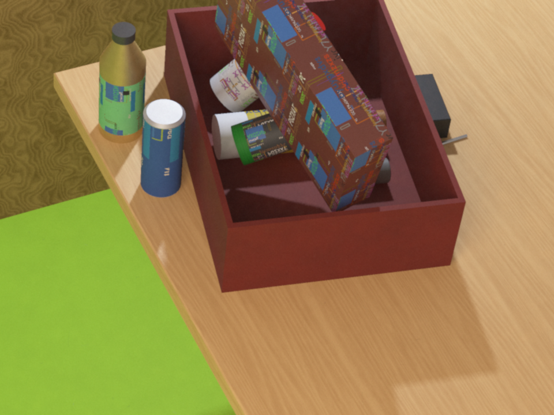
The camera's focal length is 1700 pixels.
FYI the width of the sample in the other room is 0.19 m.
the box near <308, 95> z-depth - 1.99 m
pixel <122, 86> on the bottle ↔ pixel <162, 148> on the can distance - 0.11 m
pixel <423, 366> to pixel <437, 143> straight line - 0.29 m
